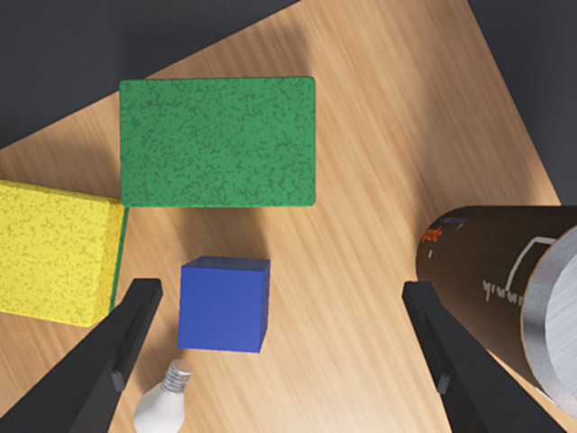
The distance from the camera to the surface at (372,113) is 0.23 meters.
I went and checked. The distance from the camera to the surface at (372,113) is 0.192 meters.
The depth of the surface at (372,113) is 0.192 meters.
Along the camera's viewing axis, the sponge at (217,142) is 0.173 meters out.
